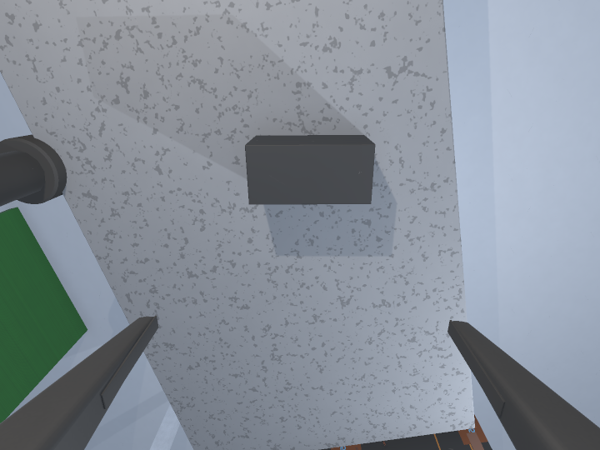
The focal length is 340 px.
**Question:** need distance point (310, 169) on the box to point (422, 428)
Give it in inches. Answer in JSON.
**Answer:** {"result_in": 22}

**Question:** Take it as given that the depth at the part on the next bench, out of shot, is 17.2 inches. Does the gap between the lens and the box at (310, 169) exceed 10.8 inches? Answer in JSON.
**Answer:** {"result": true}

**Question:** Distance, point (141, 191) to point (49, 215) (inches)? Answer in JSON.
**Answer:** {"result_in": 48.8}

